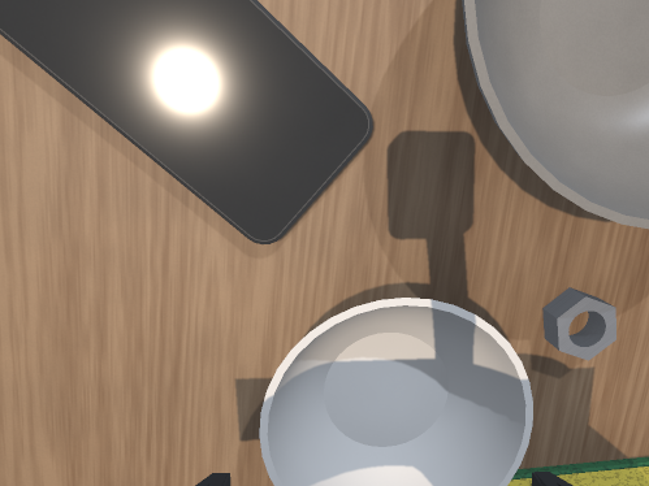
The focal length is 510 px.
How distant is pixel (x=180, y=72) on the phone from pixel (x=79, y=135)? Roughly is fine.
5 cm.
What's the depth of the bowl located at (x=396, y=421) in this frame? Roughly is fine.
22 cm.
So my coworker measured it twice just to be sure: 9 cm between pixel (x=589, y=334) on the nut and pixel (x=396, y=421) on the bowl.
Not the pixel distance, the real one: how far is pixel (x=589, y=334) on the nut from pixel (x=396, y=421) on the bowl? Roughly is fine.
9 cm.
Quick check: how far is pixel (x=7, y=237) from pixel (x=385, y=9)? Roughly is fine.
16 cm.
